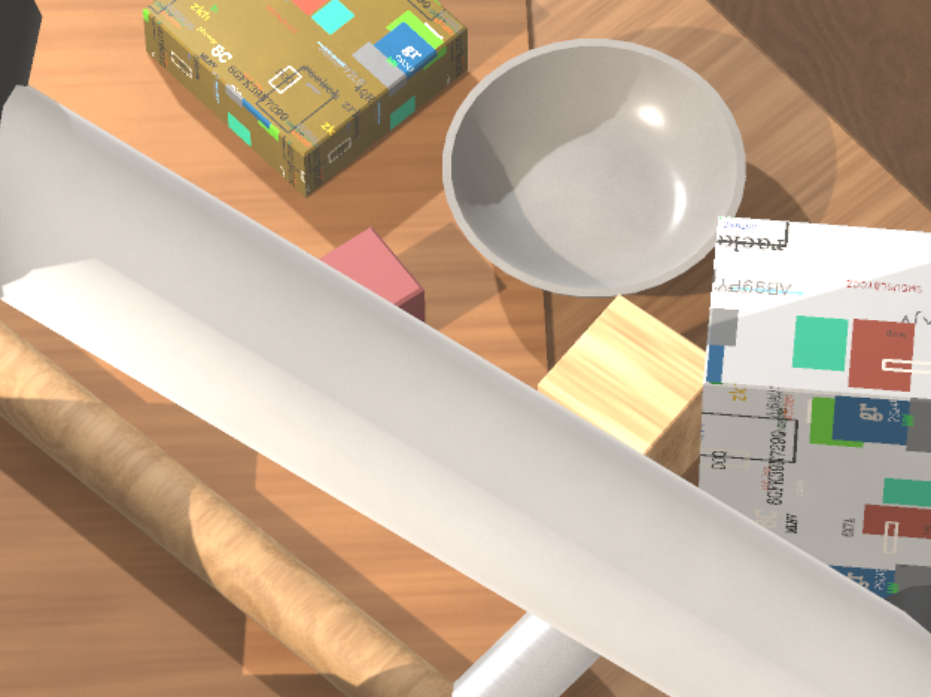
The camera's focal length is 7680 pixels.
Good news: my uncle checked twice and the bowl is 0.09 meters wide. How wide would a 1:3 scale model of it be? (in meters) 0.03 meters.
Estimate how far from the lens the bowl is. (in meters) Approx. 2.3 meters.
